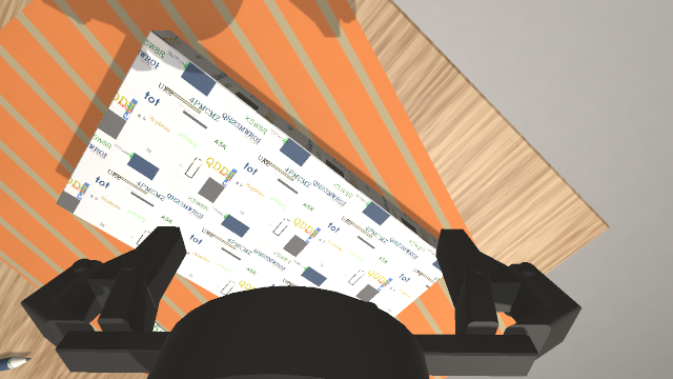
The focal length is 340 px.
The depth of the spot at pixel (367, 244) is 24.3 cm.
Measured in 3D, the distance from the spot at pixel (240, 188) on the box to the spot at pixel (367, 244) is 9.6 cm.
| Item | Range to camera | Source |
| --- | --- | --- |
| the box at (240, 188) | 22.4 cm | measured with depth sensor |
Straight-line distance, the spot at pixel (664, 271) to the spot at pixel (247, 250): 178.1 cm.
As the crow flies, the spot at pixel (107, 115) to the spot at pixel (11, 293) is 21.3 cm.
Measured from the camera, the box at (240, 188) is 22.4 cm away.
